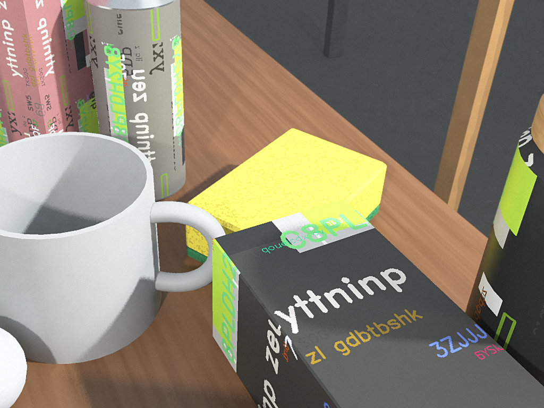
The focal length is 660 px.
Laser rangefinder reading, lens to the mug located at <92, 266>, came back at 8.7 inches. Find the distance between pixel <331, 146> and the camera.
About 12.7 inches.

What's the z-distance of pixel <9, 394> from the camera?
About 8.4 inches.

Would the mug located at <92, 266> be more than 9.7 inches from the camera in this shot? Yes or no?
No.

